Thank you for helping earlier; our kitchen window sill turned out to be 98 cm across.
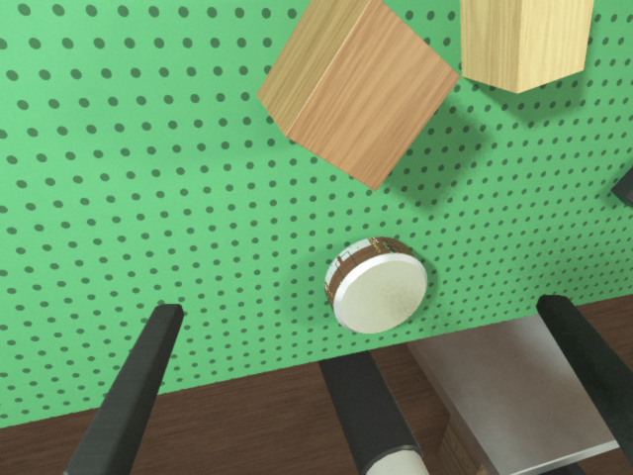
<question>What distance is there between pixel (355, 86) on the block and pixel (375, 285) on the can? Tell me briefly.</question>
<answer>Close to 17.9 cm.</answer>
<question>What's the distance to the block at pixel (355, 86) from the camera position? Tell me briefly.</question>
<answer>17.8 cm from the camera.</answer>
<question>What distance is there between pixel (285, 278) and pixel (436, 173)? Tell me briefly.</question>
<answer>Roughly 15.2 cm.</answer>
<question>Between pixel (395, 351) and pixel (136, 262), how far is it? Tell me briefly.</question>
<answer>Somewhere around 178.4 cm.</answer>
